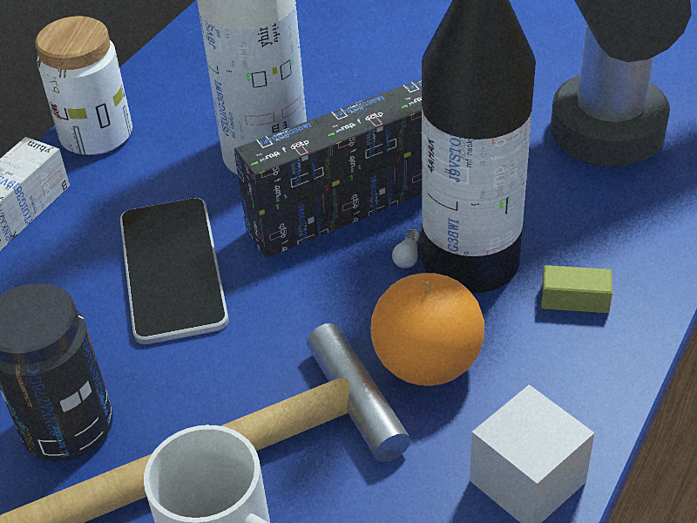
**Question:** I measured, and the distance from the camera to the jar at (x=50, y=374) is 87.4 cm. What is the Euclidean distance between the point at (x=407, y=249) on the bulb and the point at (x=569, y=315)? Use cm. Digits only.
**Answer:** 16.1

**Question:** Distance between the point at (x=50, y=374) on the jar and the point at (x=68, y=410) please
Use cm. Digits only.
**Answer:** 4.6

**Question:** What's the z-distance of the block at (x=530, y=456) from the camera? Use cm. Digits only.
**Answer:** 85.8

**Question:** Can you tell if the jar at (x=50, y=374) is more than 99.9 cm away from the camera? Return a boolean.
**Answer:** false

